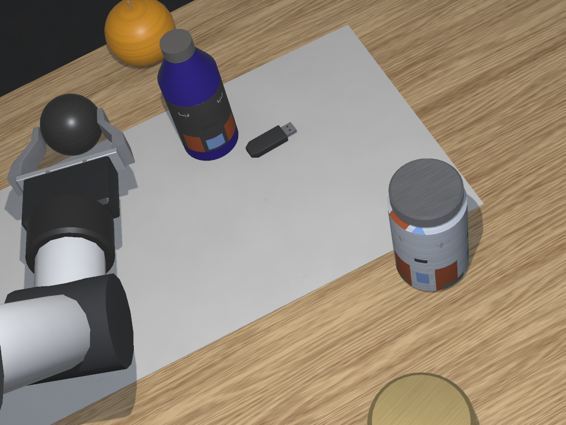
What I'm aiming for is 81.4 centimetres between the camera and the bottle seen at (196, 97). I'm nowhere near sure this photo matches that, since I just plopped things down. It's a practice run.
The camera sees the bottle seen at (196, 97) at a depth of 94 centimetres.
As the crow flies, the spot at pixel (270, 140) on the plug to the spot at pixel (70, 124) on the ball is 20.5 centimetres.
